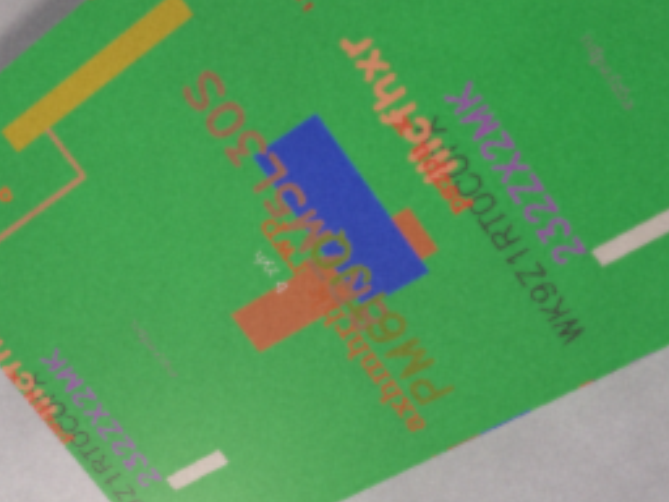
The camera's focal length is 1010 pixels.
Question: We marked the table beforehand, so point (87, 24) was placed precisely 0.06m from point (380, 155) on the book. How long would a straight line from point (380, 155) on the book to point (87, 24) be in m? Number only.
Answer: 0.06

